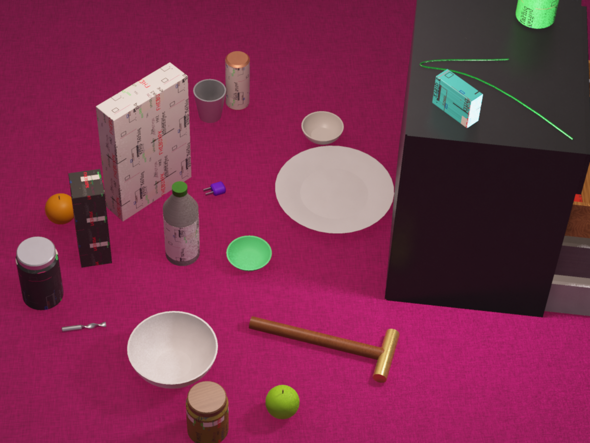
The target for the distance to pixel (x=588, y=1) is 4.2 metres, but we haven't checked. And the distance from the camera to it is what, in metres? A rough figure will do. 3.4
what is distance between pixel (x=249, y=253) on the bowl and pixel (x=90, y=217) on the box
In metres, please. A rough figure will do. 0.3
